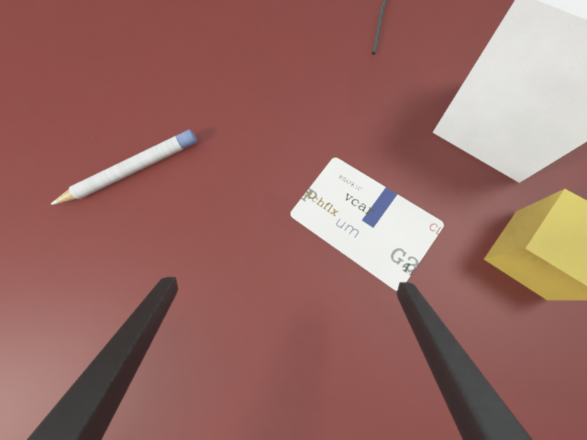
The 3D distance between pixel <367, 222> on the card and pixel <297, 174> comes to 0.06 meters.
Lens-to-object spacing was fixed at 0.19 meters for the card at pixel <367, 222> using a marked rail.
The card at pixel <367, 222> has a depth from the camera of 0.19 meters.
